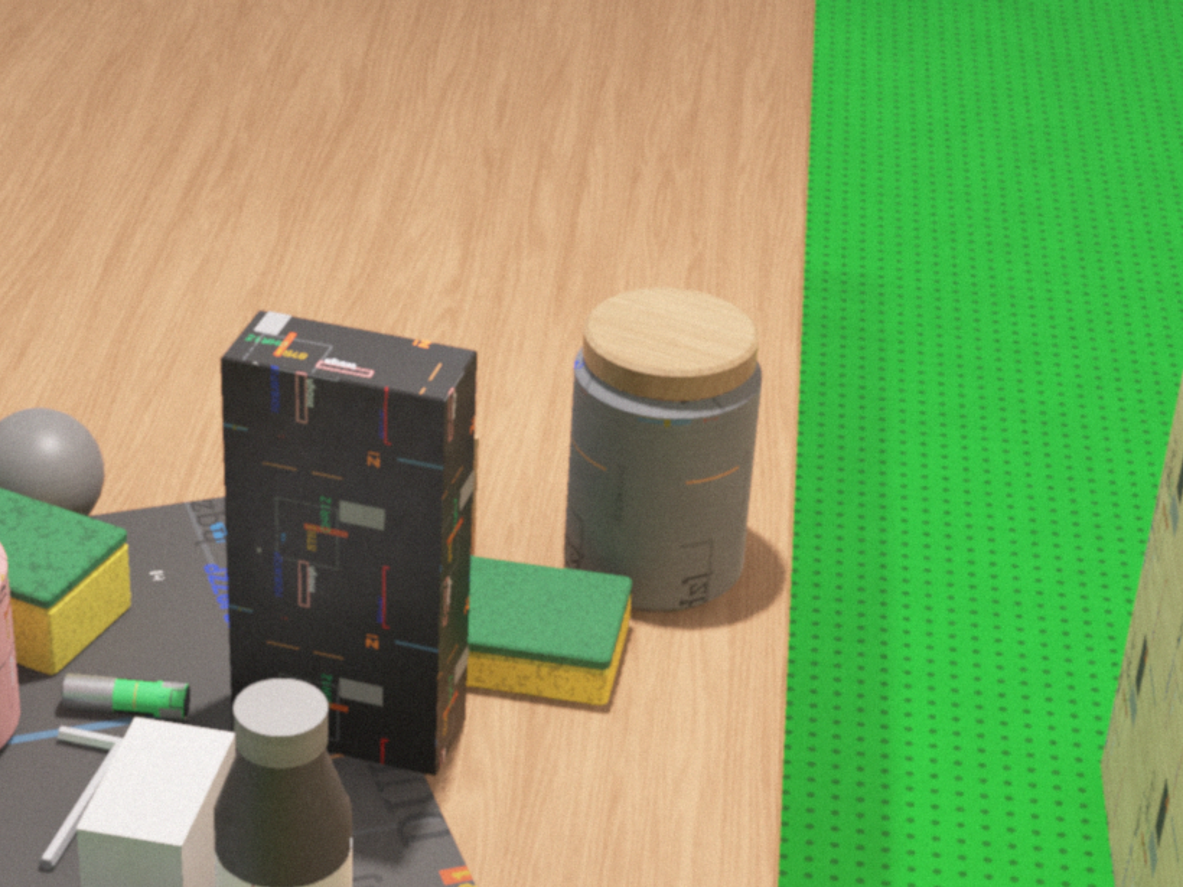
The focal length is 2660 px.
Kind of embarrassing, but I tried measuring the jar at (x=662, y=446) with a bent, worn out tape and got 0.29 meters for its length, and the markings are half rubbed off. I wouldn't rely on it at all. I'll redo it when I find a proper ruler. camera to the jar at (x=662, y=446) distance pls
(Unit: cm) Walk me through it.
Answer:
Actual size ≈ 13.8 cm
Endpoints: (644, 611), (676, 288)
Size in the image = sqrt((676 - 644)^2 + (611 - 288)^2) = 325 px
Distance = focal length * actual size / size in the image = 2660 * 13.8 / 325 = 112.9 cm
